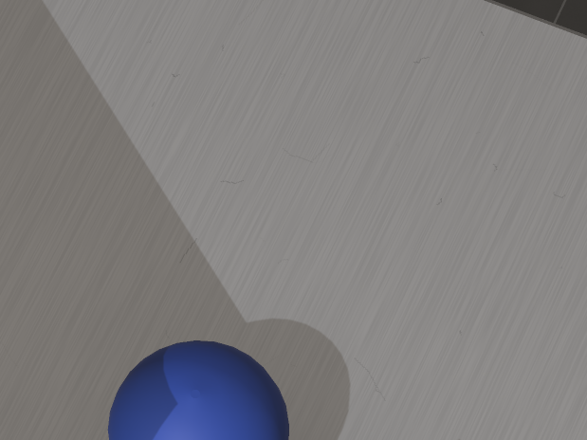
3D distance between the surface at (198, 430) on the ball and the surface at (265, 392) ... 0.02 meters
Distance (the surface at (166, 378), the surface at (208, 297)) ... 0.06 meters
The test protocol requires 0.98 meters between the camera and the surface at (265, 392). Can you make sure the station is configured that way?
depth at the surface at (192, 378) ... 0.91 meters
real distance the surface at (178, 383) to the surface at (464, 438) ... 0.08 meters
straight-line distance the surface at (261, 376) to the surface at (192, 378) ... 0.02 meters
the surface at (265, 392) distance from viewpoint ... 0.92 meters
